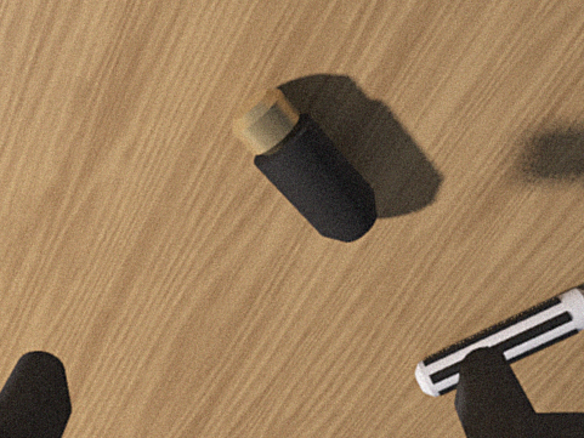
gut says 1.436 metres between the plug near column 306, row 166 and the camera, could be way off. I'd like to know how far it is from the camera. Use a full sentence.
Measured from the camera, the plug near column 306, row 166 is 0.173 metres away.

